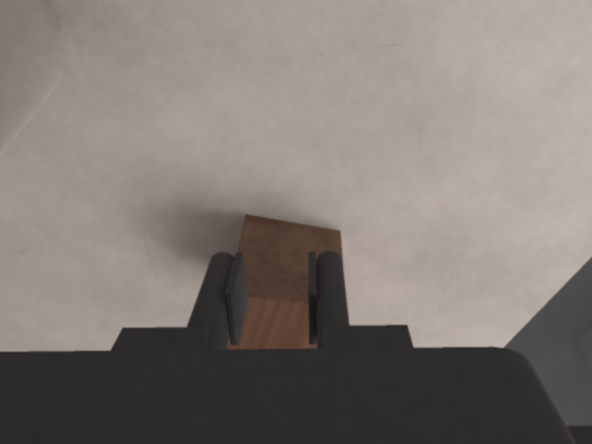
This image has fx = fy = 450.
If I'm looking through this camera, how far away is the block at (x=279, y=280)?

19 centimetres

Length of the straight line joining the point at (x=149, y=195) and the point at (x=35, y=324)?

14.2 centimetres

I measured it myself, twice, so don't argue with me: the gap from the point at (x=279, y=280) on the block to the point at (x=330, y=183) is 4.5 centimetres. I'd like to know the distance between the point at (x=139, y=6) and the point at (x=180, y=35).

1.4 centimetres

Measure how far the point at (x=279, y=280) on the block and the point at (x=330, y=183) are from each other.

4.5 centimetres

